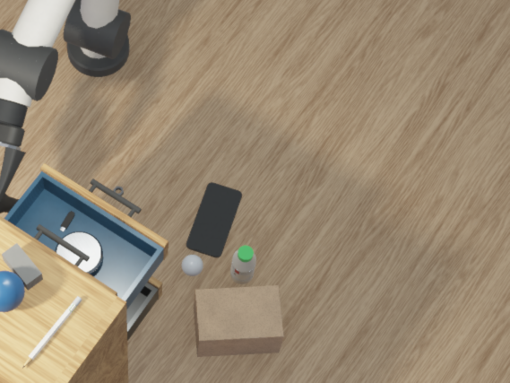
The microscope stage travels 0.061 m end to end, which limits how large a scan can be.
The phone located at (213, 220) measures 0.07 m across.
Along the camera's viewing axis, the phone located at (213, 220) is 2.71 m out.
